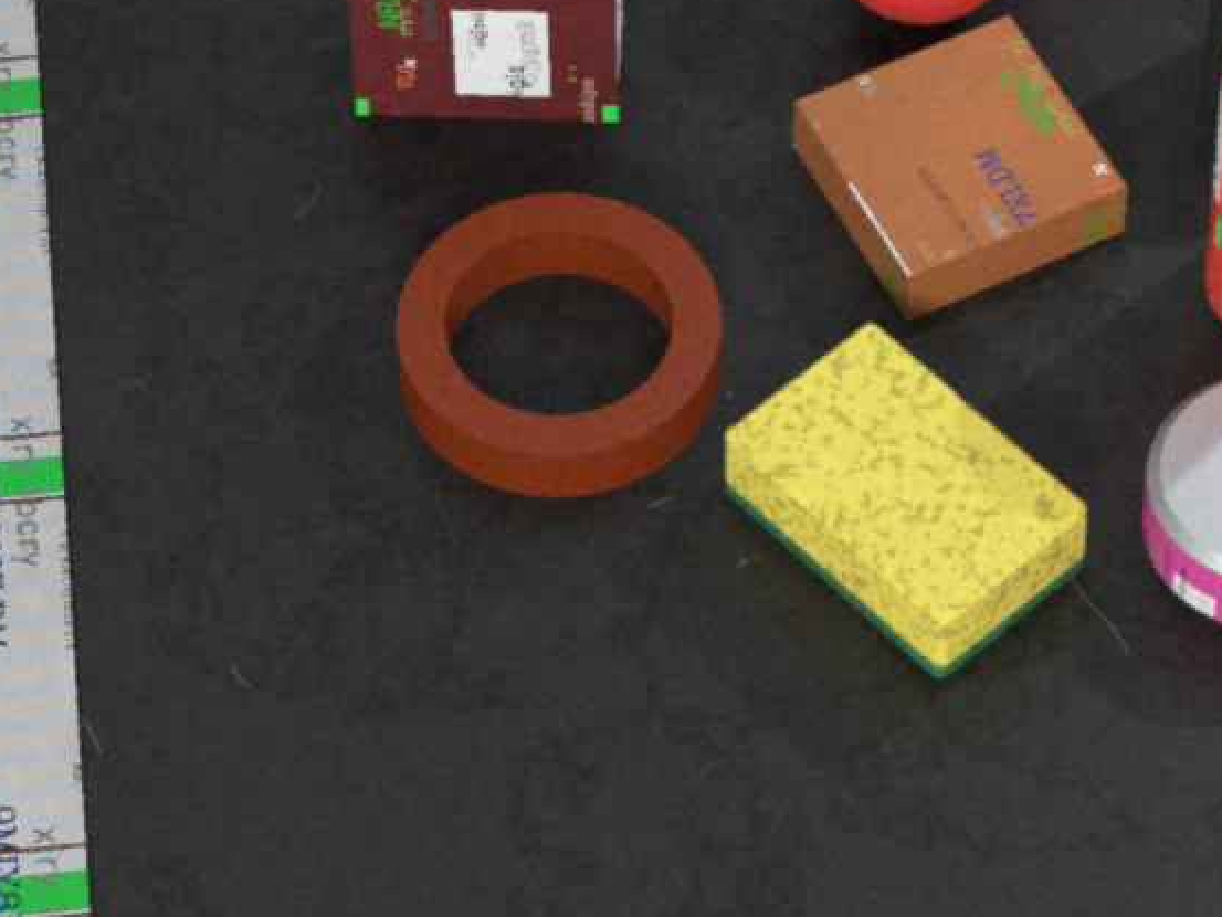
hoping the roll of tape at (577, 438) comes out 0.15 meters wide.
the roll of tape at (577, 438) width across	0.11 meters.
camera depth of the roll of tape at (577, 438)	2.12 meters.
